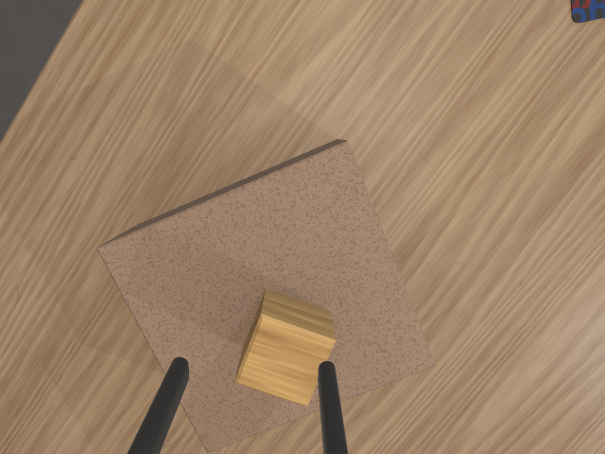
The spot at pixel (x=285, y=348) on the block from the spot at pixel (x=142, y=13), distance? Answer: about 15.5 centimeters
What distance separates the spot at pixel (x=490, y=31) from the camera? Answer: about 19.4 centimeters
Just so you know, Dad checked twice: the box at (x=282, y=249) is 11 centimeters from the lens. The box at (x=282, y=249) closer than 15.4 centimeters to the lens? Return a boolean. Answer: true
